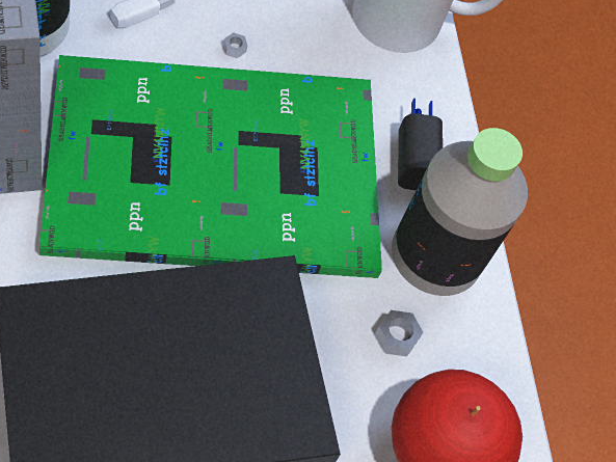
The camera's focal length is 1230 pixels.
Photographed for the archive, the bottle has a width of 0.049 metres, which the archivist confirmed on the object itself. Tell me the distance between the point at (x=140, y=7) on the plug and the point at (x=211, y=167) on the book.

~0.113 metres

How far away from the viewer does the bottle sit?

~0.587 metres

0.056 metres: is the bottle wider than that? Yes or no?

no

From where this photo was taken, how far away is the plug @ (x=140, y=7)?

~0.718 metres

